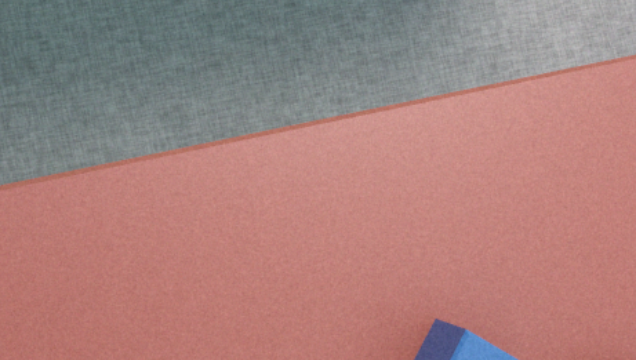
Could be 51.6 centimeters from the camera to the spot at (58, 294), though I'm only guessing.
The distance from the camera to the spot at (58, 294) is 28.9 centimeters.
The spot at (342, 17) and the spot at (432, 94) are 15.5 centimeters apart.
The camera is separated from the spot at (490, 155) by 31.5 centimeters.
